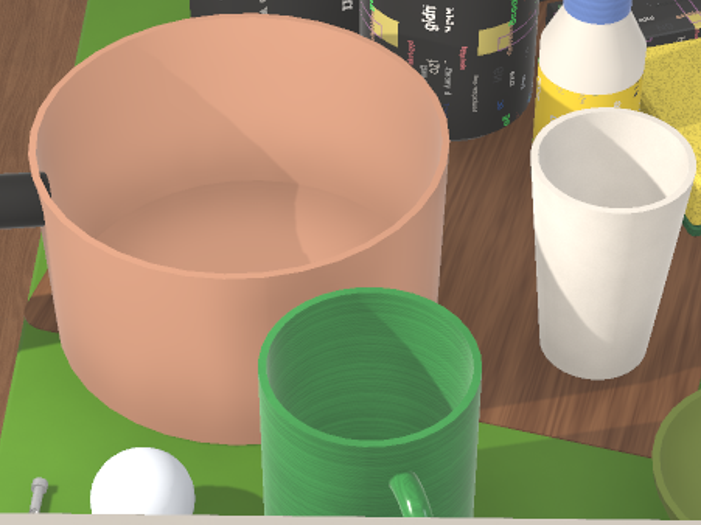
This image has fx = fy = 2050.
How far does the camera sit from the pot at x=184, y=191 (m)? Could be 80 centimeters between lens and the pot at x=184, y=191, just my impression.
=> ~0.949 meters.
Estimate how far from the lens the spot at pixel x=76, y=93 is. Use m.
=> ~0.871 meters.
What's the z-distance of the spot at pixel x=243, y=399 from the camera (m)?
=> ~0.82 meters.
